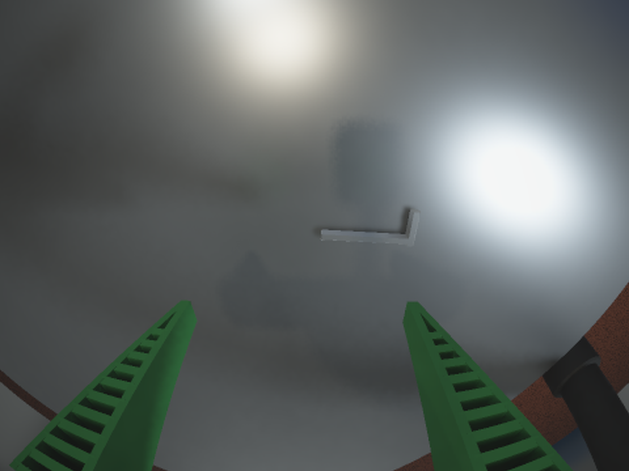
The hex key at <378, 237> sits 0.176 m from the camera.
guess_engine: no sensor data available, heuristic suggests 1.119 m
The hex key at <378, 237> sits 0.176 m from the camera.
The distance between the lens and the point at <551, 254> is 0.188 m.
